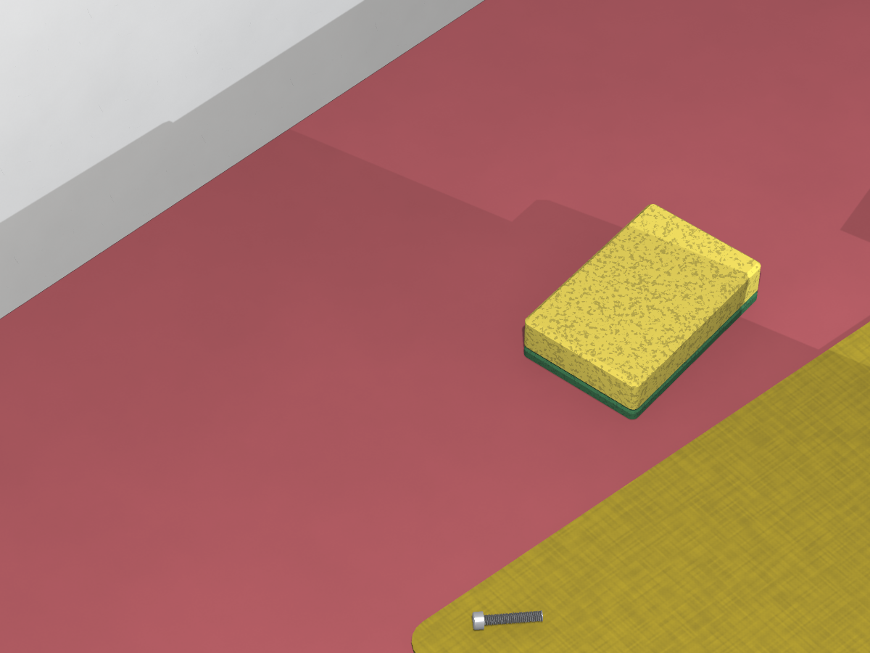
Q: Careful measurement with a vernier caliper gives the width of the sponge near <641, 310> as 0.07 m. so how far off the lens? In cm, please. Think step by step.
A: True span = 7.0 cm (your figure)
Opposite edges: (591, 258), (693, 361)
Apparent span = √((693 - 591)² + (361 - 258)²) = 145 px
Focal length ≈ 2800 px
Distance = focal length · true span / apparent span = 2800 · 7.0 / 145 = 135.2 cm
